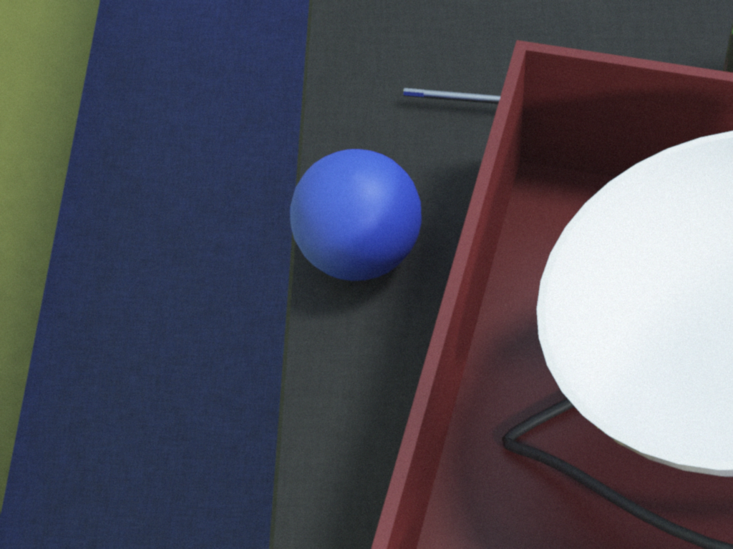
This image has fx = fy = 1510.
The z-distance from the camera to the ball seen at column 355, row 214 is 623 mm.
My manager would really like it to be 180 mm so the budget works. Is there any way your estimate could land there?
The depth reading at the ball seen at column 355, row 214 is 623 mm.
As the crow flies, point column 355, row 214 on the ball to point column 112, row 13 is 1265 mm.
